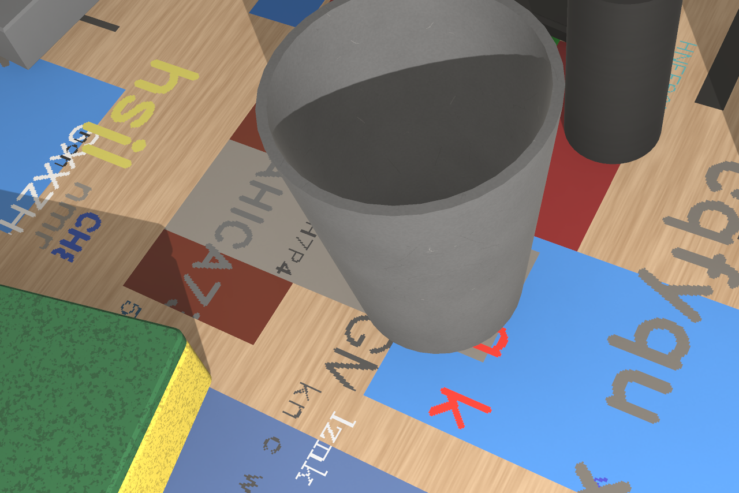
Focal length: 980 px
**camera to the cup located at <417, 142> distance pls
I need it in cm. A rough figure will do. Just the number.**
32

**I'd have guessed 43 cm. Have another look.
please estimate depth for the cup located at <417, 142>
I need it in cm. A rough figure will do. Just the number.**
32

